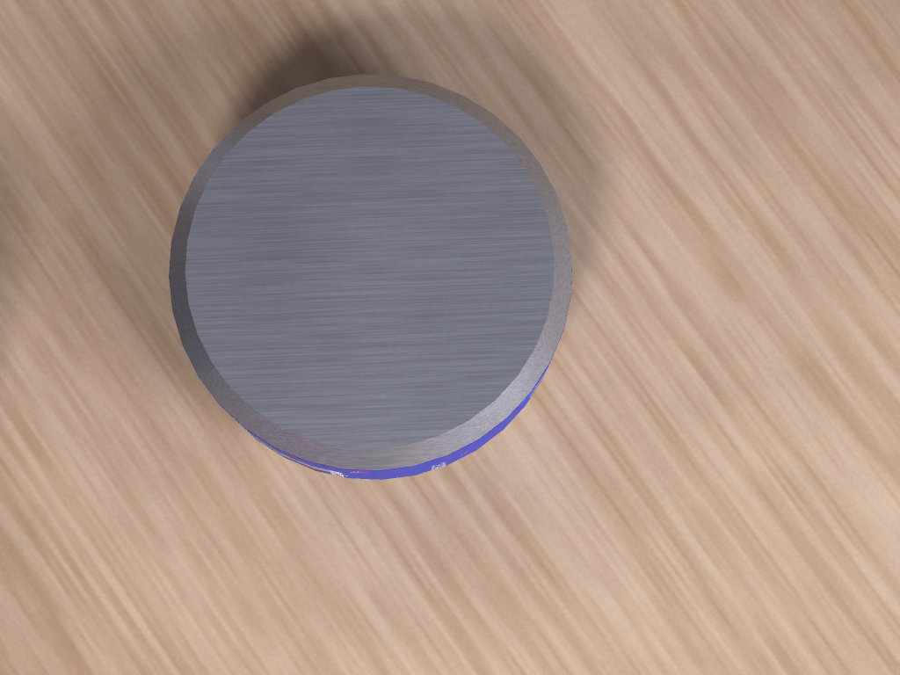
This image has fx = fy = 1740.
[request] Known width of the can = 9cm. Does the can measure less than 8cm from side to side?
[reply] no
